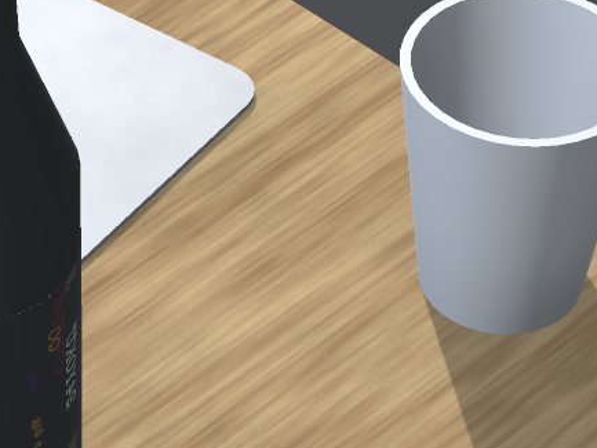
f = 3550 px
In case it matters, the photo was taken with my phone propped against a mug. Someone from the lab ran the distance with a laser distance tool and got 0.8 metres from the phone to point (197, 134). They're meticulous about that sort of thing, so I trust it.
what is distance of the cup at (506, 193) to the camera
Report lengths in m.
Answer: ~0.72 metres
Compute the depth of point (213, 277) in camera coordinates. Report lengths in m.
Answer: ~0.77 metres
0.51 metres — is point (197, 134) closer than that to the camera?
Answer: no
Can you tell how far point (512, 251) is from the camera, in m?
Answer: ~0.74 metres
